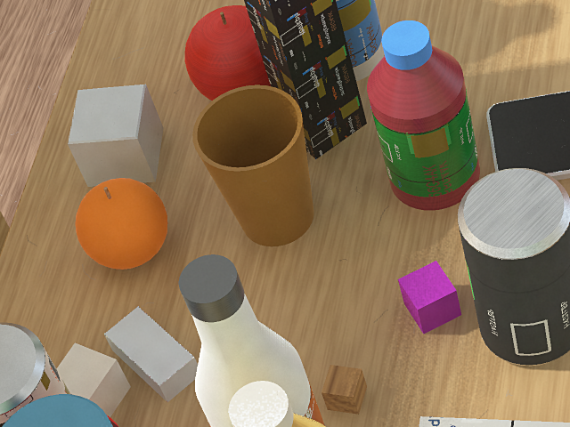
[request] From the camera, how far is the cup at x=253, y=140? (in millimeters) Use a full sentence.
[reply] The range from the camera to the cup at x=253, y=140 is 1148mm.
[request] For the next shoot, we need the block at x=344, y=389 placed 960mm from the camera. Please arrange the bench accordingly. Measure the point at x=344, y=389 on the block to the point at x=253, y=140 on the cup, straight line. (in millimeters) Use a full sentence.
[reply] Between the point at x=344, y=389 on the block and the point at x=253, y=140 on the cup, the distance is 195mm.
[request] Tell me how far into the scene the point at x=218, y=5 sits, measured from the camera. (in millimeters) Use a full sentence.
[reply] The point at x=218, y=5 is at a depth of 1308mm.
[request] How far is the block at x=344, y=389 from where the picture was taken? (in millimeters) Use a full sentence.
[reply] The block at x=344, y=389 sits 1048mm from the camera.
